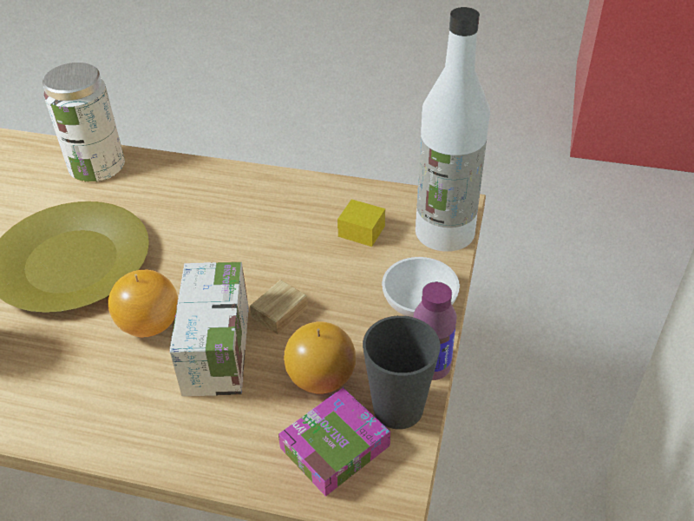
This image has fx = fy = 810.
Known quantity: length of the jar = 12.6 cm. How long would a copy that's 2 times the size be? 25.2 cm
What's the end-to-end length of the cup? 9.1 cm
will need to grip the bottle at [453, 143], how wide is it 5.7 cm
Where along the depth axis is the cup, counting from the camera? 65.3 cm
